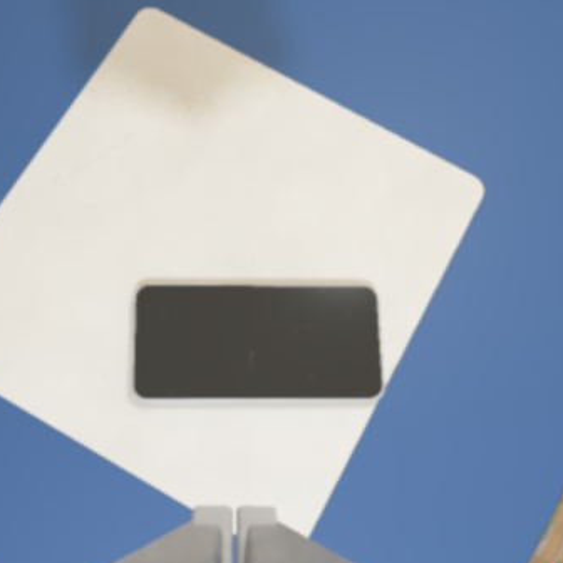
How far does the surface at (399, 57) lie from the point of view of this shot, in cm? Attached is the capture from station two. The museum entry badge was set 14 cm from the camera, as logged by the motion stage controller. 48.9 cm
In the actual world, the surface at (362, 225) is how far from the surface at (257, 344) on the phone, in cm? 11.1 cm
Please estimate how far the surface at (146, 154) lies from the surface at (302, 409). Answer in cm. 20 cm
